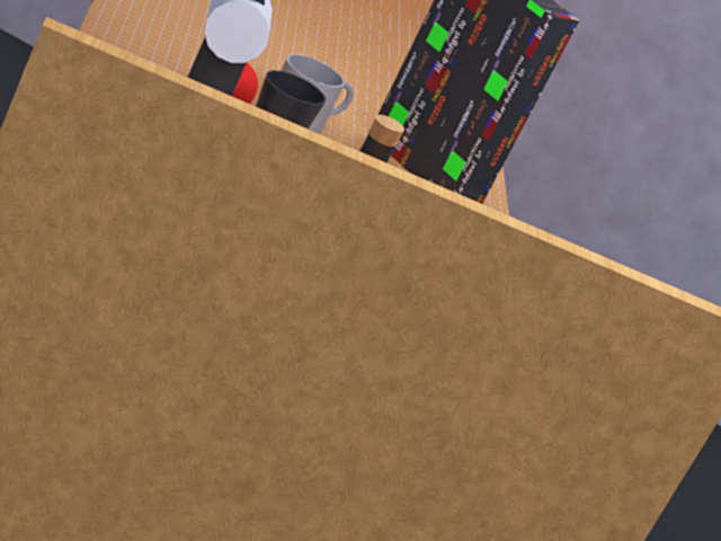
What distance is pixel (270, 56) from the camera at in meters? 2.8
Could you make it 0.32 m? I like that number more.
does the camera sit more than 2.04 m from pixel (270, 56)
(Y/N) Y
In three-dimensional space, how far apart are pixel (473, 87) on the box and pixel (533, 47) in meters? 0.11
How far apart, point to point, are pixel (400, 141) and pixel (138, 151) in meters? 1.11
